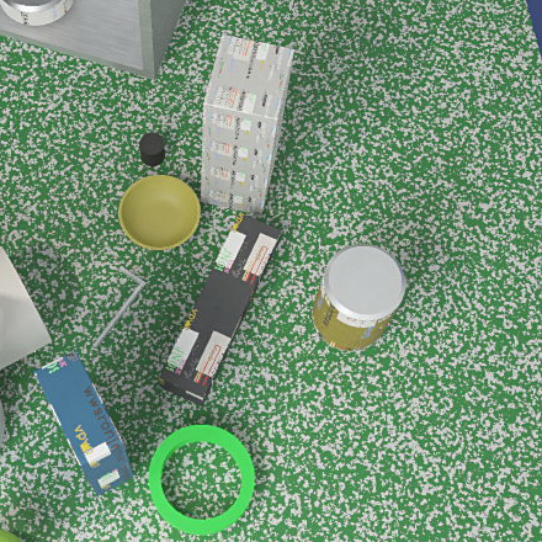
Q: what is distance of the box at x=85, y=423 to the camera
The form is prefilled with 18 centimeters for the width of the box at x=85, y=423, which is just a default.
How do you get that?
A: True size ≈ 3.8 cm
Edge pixels: (64, 434), (107, 412)
Size in the image = √((107 − 64)² + (434 − 412)²) = 48 px
Focal length ≈ 1060 px
Depth = focal length × true size ÷ size in the image = 1060 × 3.8 ÷ 48 = 83.9 cm
